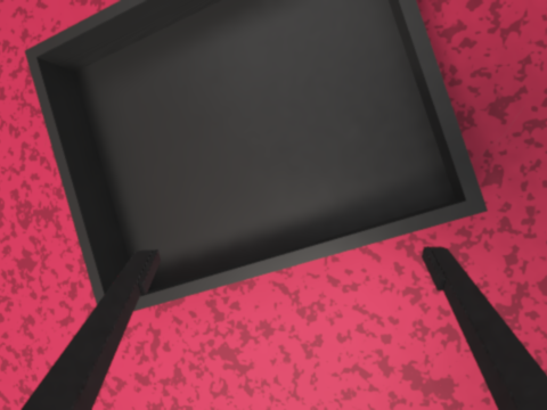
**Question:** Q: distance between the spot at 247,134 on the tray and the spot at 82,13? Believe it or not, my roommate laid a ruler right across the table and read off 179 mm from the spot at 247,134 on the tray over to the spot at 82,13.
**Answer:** 179 mm

